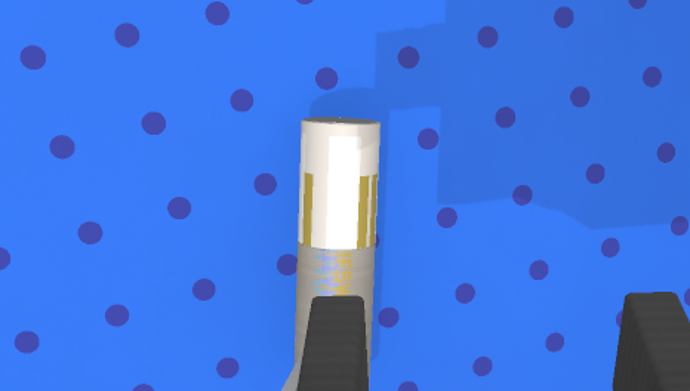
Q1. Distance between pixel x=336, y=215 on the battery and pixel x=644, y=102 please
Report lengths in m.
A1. 0.089 metres

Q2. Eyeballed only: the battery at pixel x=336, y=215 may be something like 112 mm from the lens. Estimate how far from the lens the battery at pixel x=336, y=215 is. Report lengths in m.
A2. 0.183 metres

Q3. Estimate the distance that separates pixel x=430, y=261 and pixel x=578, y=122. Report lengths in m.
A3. 0.053 metres

